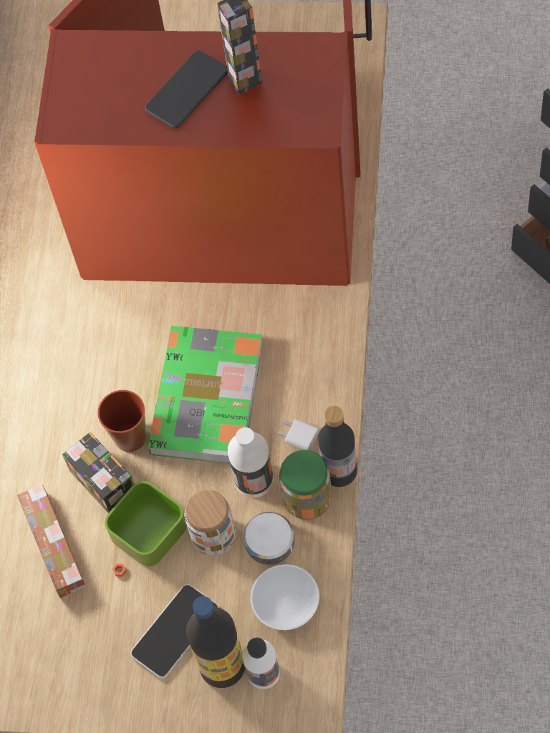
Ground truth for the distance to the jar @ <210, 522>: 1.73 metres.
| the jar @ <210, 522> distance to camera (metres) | 1.73 |
